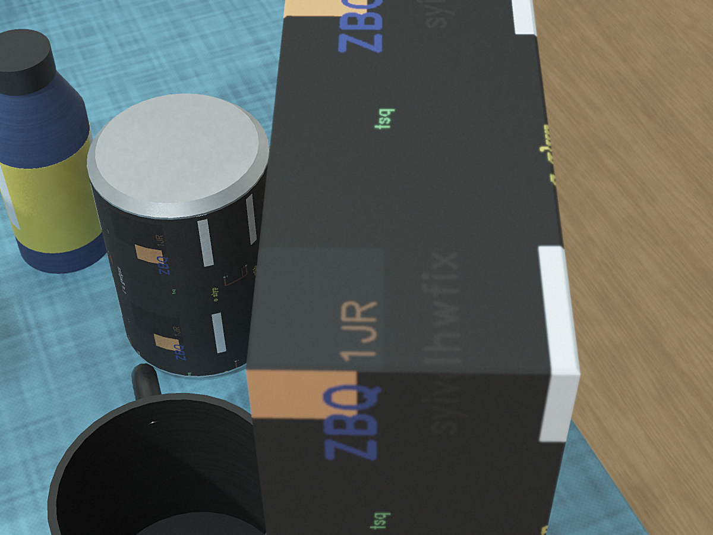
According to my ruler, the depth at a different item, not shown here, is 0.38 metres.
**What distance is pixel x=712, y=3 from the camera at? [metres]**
It's 2.037 metres away.

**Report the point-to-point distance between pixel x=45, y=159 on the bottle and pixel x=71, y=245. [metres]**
roughly 0.056 metres

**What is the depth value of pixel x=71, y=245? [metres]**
Around 0.573 metres.

